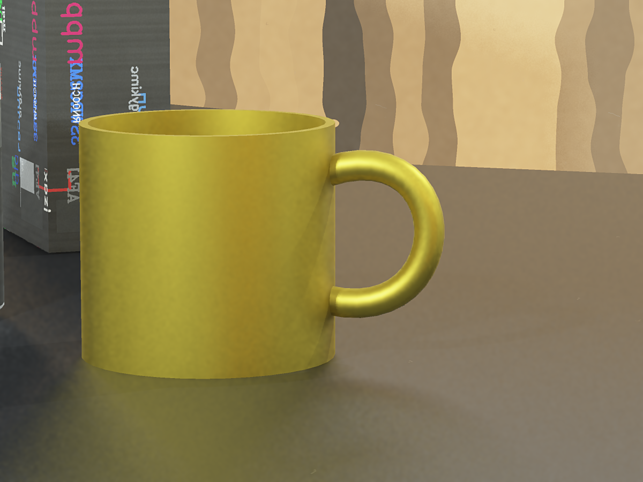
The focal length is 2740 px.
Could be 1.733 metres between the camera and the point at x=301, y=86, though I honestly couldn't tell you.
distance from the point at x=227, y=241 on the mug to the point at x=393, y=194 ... 0.448 metres
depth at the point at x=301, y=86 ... 1.797 metres
